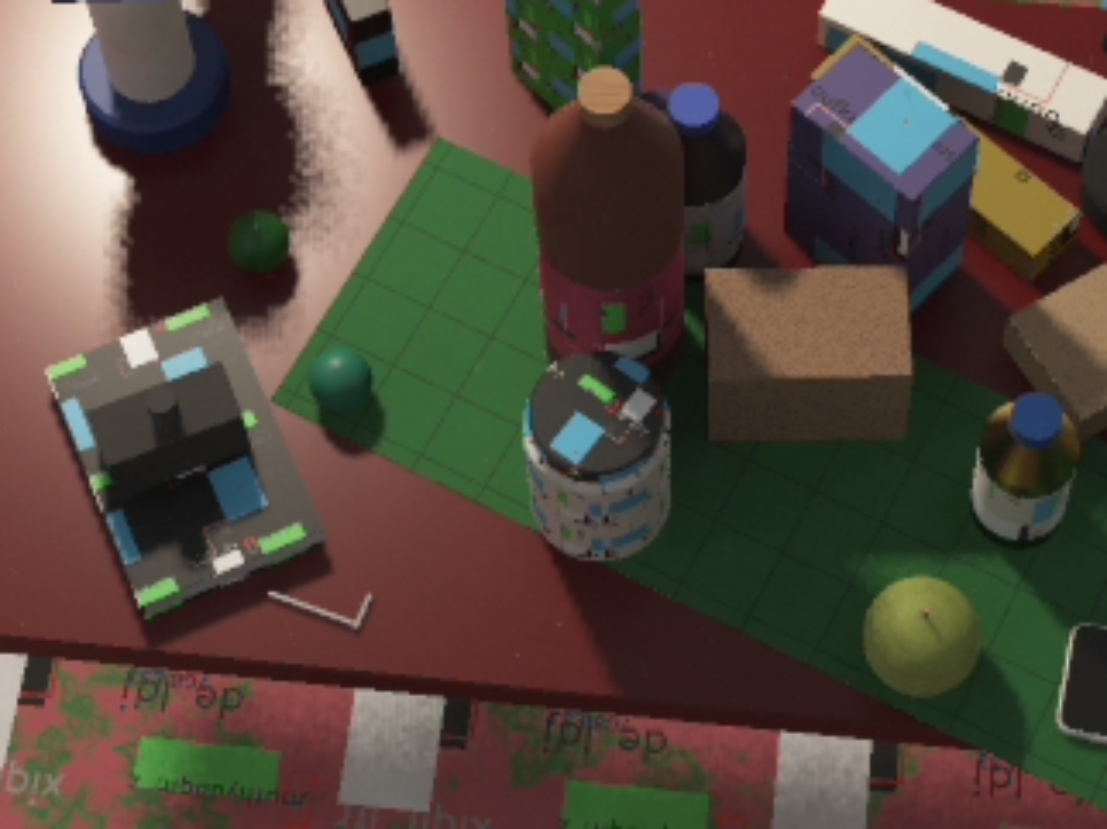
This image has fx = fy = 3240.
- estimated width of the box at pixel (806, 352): 0.12 meters.
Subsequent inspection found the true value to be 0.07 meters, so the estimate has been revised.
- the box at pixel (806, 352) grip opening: 0.07 meters.
